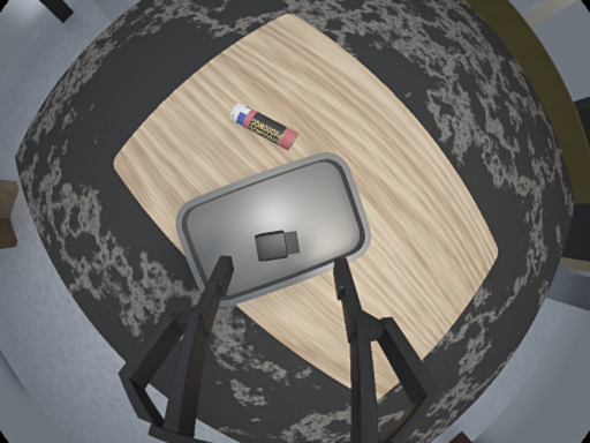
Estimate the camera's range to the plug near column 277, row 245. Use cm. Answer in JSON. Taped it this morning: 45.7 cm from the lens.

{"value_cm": 45.7}

